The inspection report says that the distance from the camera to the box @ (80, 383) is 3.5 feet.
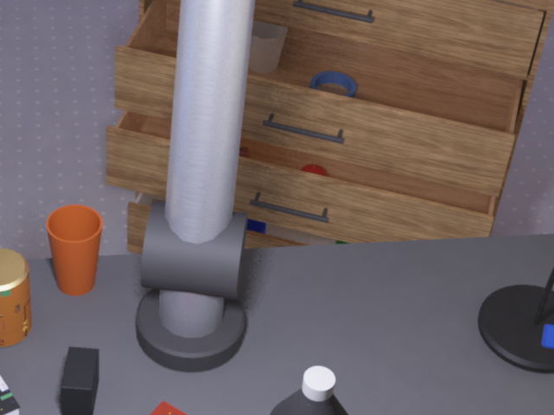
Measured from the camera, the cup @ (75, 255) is 3.8 feet away.
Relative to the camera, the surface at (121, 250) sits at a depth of 6.9 feet.
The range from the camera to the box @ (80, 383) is 3.5 feet.
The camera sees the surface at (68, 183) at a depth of 7.2 feet.
